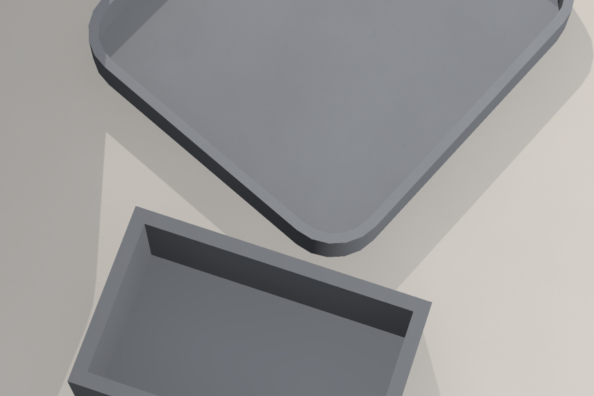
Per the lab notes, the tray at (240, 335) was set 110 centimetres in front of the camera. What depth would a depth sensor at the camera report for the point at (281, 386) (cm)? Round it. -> 109 centimetres.
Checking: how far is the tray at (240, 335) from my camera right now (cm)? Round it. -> 110 centimetres.
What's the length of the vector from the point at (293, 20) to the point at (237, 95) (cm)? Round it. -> 7 centimetres.
